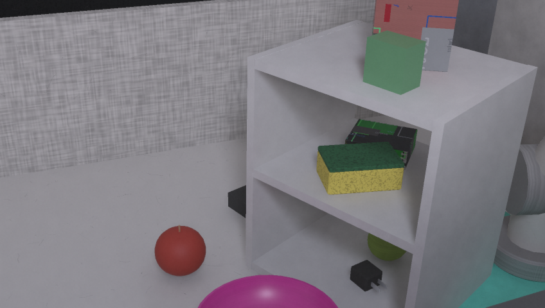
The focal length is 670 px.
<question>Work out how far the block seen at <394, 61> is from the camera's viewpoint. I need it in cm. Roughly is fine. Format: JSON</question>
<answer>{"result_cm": 74}</answer>
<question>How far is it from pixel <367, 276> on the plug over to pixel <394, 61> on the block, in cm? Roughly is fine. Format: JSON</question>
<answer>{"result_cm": 33}</answer>
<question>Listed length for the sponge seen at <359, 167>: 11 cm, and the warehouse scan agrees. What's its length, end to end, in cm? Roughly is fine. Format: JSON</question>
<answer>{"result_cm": 11}</answer>
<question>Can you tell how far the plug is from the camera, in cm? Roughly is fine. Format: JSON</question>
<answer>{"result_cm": 89}</answer>
